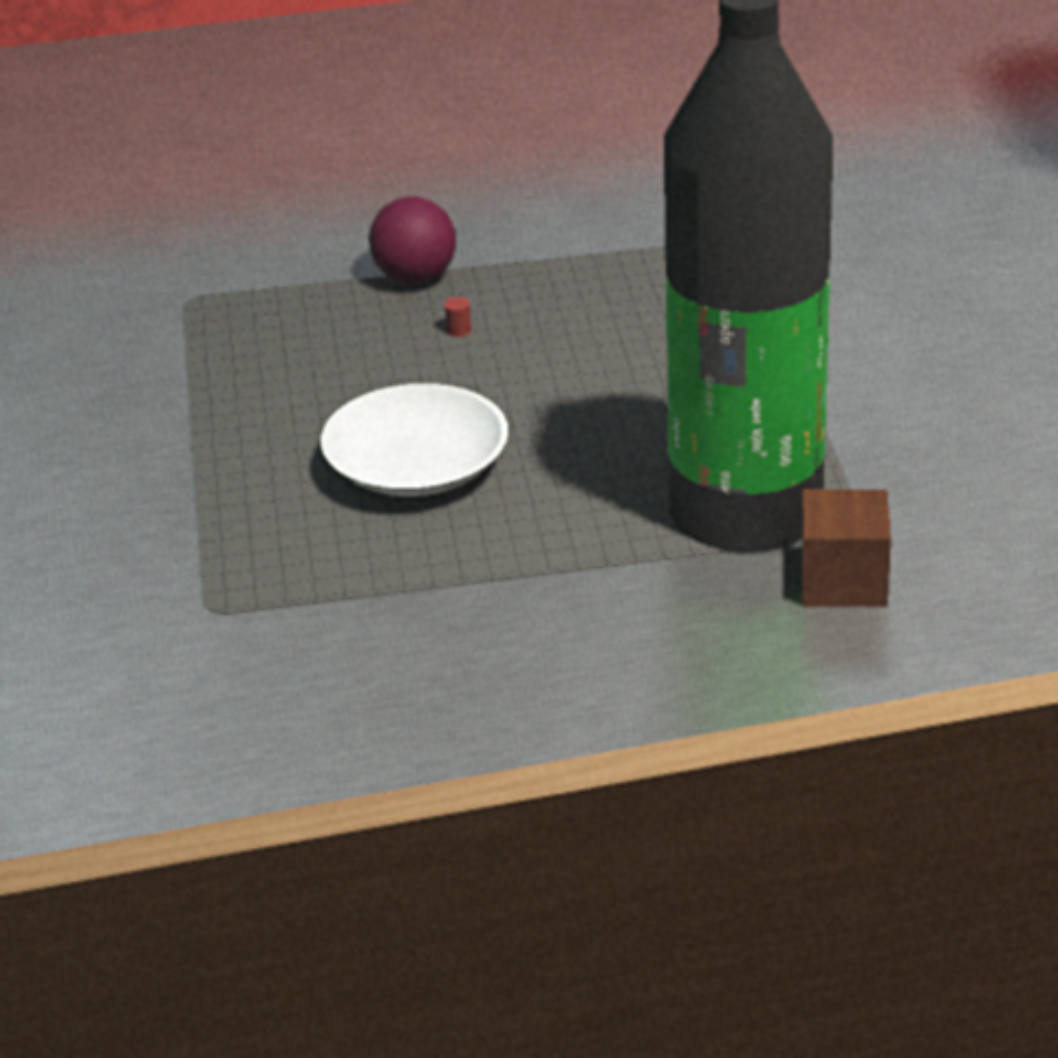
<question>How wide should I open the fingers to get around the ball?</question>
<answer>0.05 m</answer>
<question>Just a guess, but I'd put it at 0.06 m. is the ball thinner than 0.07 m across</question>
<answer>yep</answer>
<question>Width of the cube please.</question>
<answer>0.05 m</answer>
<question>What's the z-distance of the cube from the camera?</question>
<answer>1.34 m</answer>
